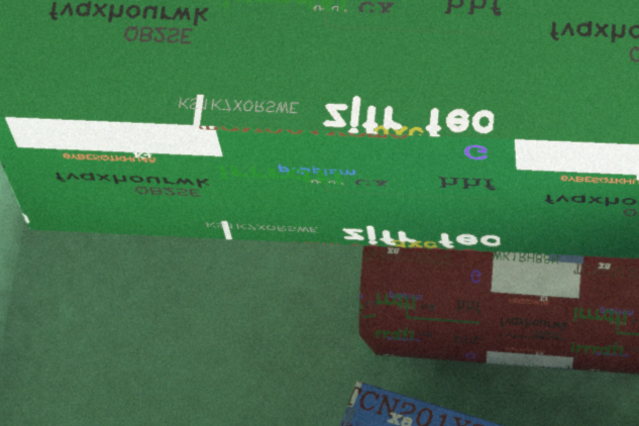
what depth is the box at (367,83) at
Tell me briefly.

Looks like 744 mm.

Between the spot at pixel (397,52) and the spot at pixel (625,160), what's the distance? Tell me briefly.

roughly 71 mm

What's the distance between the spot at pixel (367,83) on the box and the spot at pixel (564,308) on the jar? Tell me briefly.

approx 174 mm

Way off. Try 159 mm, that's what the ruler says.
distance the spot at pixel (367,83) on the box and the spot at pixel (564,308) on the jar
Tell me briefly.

You said it's 159 mm.

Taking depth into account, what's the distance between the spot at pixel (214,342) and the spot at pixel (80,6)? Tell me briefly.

I get 192 mm.

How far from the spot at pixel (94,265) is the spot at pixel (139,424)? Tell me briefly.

61 mm

